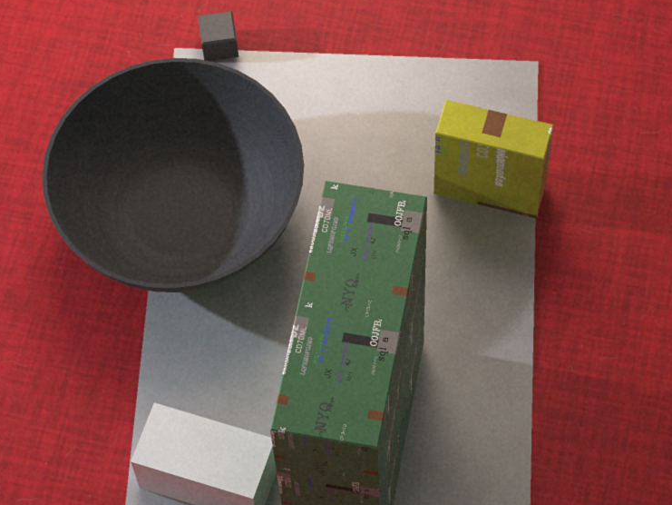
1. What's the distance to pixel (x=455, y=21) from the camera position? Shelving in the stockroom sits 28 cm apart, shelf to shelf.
152.7 cm
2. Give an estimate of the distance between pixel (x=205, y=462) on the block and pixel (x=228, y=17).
35.2 cm
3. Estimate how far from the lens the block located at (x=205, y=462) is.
132.4 cm
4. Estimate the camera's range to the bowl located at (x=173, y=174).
146.9 cm
